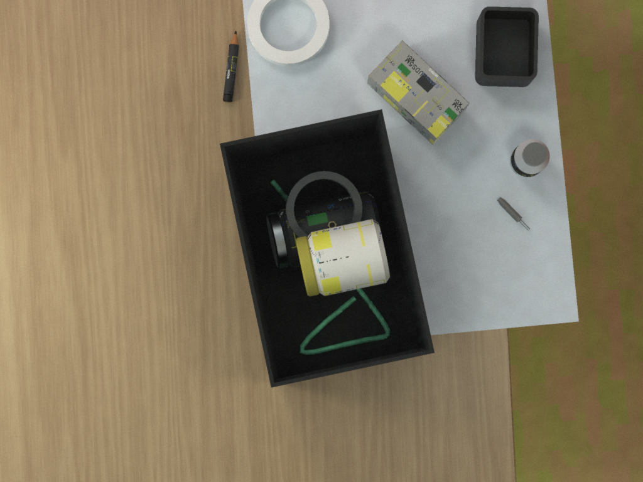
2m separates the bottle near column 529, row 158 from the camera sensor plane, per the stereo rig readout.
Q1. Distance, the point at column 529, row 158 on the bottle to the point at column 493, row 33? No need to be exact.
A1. 0.2m

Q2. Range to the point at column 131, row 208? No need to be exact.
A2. 2.1m

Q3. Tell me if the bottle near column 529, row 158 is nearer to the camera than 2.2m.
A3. Yes

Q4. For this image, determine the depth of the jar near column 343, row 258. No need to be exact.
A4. 1.9m

